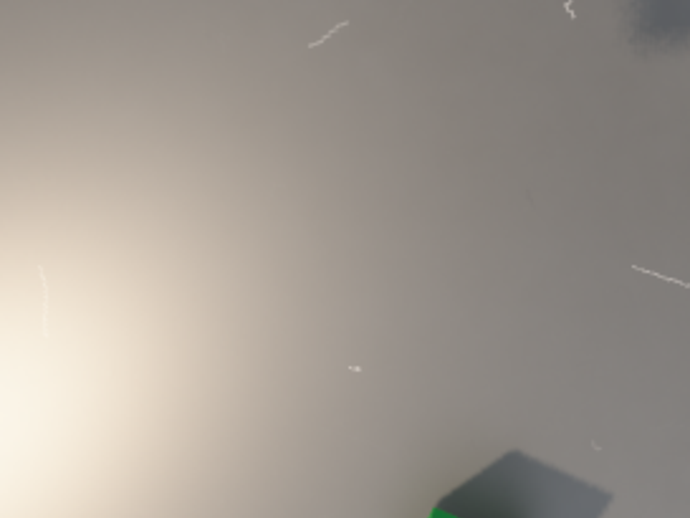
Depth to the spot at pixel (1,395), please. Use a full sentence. The spot at pixel (1,395) has a depth from the camera of 8.4 inches.
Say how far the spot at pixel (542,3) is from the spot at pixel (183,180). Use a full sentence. The 3D distance between the spot at pixel (542,3) and the spot at pixel (183,180) comes to 2.8 inches.
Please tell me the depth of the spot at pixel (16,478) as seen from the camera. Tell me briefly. The depth of the spot at pixel (16,478) is 8.7 inches.
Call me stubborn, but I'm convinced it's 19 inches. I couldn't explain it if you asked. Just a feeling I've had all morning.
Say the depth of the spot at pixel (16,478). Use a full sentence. The scene depth at the spot at pixel (16,478) is 8.7 inches.
